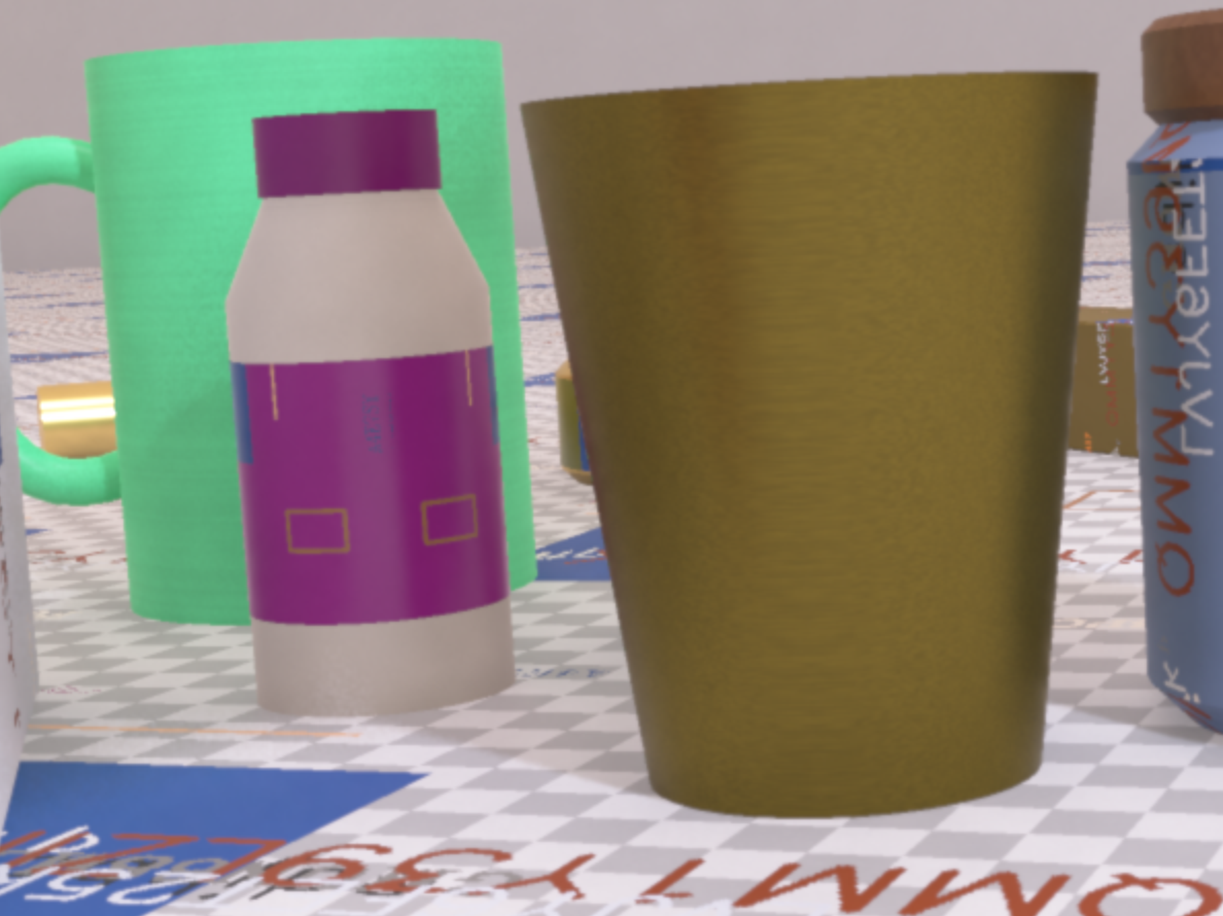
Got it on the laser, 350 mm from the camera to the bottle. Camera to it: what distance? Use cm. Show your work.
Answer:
Depth = 35.0 cm (your figure)
So the depth is 35.0 cm.
